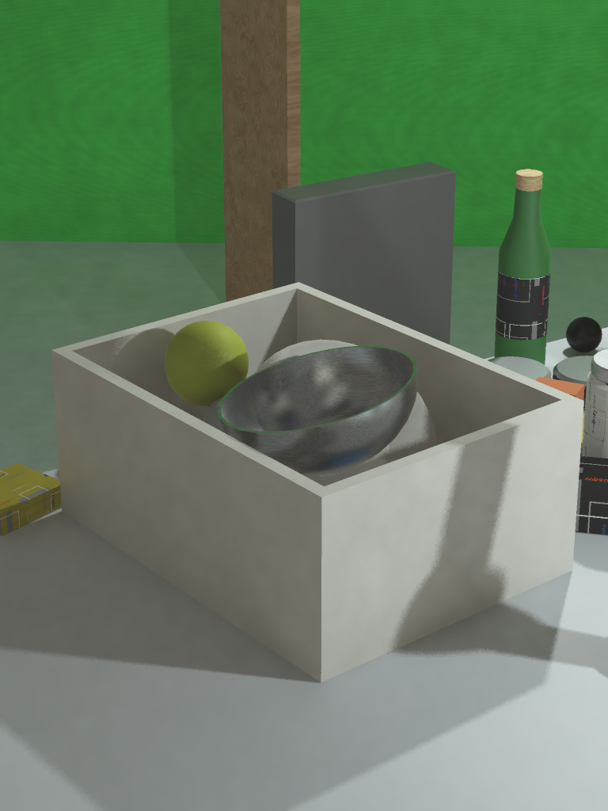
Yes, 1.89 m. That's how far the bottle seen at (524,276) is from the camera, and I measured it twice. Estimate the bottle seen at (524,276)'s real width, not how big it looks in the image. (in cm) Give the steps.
Depth = 189.0 cm (given)
Endpoints: (499, 265), (550, 267)
Size in pixels = sqrt((550 - 499)**2 + (267 - 265)**2) = 51 px
Focal length ~ 1770 px
True size = depth * size in pixels / focal length = 189.0 * 51 / 1770 = 5.4 cm
